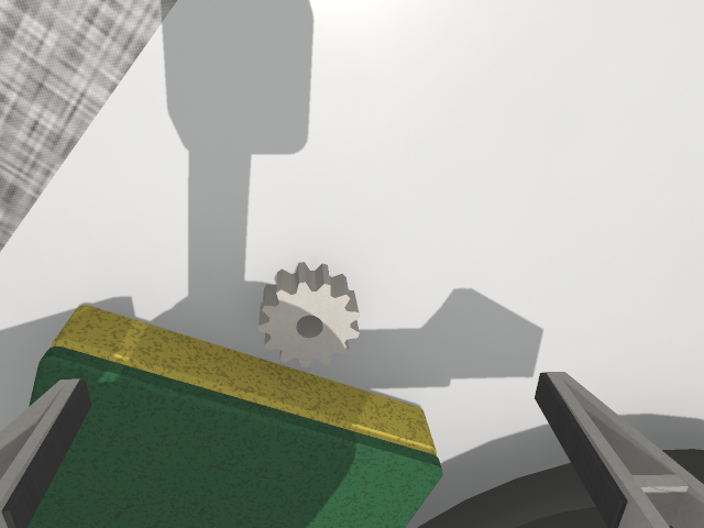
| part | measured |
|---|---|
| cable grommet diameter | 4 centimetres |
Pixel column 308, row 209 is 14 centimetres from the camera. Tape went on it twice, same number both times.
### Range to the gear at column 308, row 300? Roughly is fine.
Approx. 14 centimetres

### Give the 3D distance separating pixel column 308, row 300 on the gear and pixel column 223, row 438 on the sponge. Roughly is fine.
Approx. 4 centimetres

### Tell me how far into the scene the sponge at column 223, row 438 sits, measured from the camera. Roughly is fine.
Approx. 14 centimetres

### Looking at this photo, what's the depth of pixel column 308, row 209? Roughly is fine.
14 centimetres

